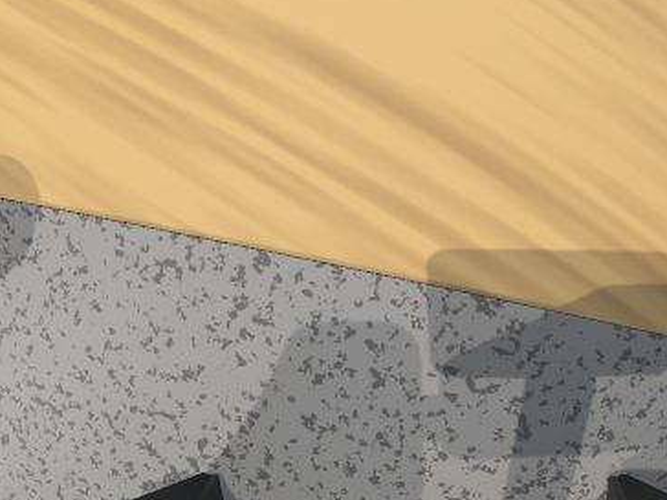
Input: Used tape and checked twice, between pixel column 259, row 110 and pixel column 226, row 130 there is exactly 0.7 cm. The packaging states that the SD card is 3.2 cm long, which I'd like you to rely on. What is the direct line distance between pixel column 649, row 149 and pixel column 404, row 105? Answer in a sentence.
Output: I get 4.4 cm.
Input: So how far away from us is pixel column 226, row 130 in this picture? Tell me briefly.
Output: 10.6 cm from the camera.
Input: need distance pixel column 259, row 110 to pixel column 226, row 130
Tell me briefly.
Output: Straight line: 0.7 cm.
